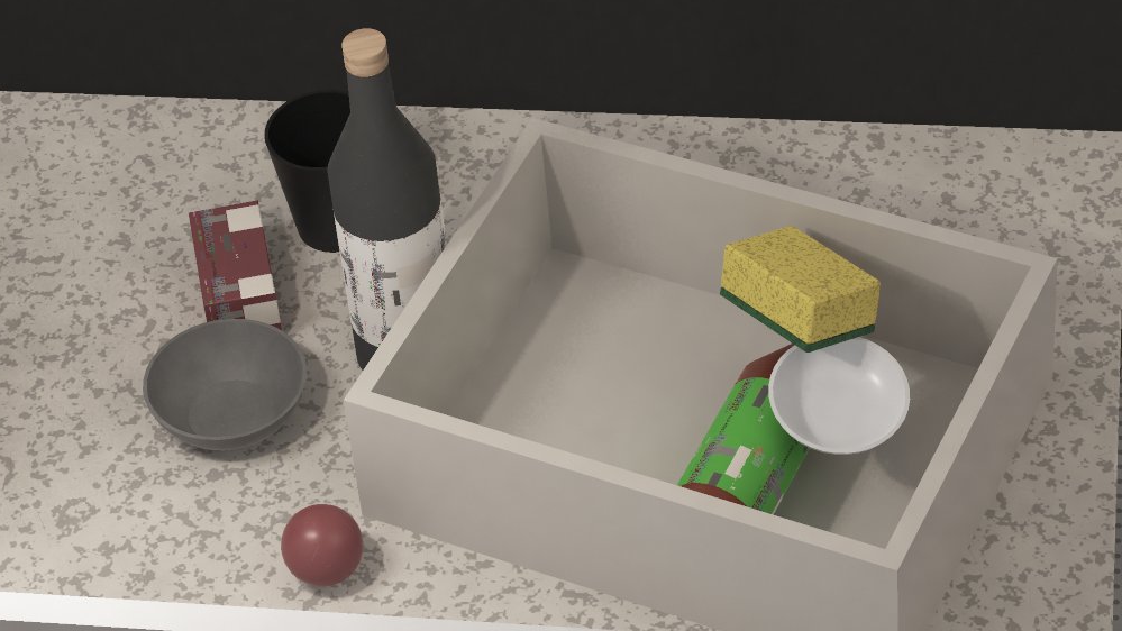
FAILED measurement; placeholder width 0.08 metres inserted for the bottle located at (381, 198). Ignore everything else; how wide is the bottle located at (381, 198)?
Approx. 0.07 metres.

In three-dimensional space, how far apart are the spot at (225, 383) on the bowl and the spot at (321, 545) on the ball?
Approx. 0.22 metres.

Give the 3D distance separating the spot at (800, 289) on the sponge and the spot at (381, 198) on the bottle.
Approx. 0.29 metres.

